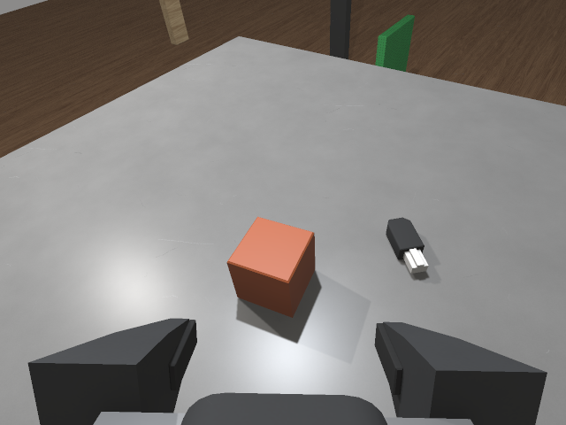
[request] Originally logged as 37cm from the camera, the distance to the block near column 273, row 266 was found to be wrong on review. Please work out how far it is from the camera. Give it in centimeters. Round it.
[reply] 22
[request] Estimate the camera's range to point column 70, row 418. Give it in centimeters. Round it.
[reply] 9
